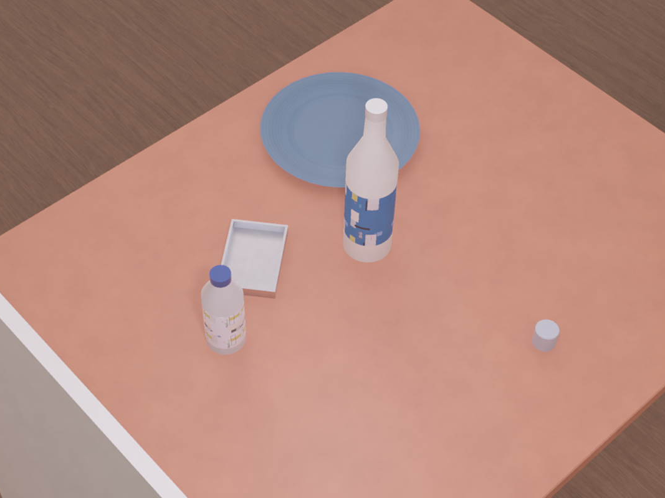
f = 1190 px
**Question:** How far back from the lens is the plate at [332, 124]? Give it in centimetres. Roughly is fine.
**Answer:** 202 centimetres from the camera.

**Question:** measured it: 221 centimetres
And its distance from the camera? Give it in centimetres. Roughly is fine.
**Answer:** It's 221 centimetres away.

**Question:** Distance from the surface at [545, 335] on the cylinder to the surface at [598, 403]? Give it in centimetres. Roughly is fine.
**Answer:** It comes to 13 centimetres.

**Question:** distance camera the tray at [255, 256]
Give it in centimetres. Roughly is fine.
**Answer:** It's 202 centimetres away.

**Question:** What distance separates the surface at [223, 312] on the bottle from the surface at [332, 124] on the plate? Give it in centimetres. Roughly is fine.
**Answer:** Straight line: 55 centimetres.

